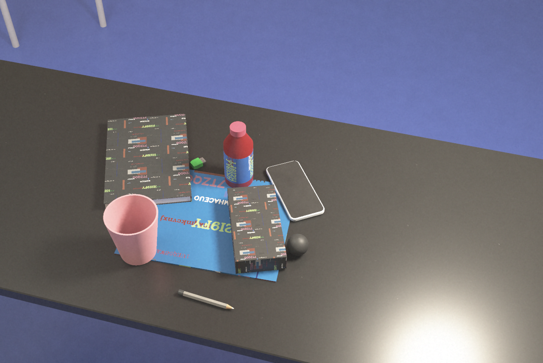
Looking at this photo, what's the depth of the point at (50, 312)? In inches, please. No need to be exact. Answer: 74 inches
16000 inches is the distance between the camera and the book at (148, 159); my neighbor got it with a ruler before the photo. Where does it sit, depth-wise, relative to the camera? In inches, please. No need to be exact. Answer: I think there's been a mix-up: it looks like 51 inches, not 16000 inches.
